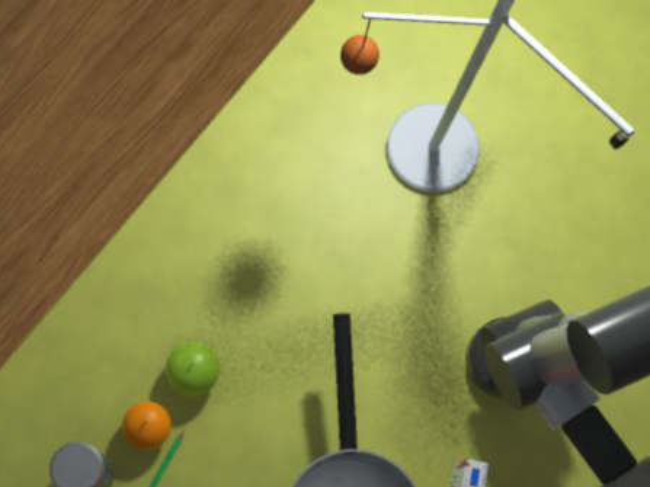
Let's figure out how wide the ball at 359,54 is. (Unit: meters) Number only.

0.04

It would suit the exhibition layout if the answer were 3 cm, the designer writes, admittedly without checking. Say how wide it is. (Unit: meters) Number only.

0.04

